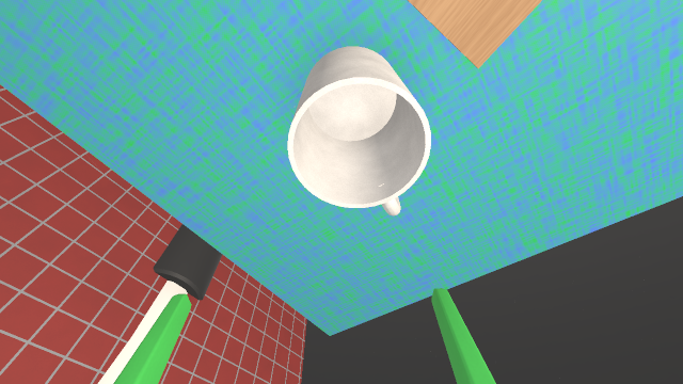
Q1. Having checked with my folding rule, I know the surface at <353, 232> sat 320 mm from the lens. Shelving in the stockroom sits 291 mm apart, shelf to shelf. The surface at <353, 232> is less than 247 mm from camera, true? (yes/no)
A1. no

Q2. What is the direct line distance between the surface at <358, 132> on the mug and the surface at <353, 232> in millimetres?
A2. about 117 mm

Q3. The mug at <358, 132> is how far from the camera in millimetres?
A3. about 251 mm

